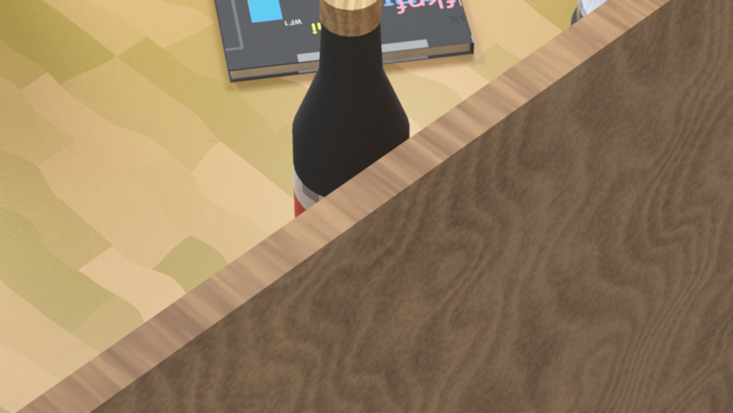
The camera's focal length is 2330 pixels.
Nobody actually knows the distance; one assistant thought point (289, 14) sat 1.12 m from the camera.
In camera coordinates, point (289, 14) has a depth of 1.44 m.
